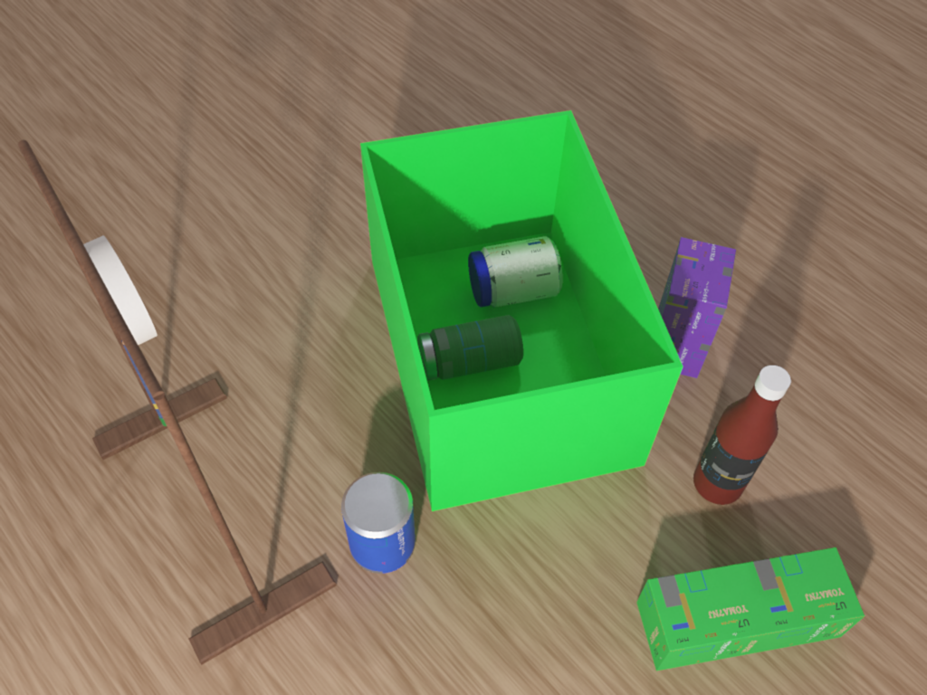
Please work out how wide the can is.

6.9cm

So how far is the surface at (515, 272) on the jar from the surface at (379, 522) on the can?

38.8cm

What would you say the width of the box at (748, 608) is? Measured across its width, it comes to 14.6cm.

14.6cm

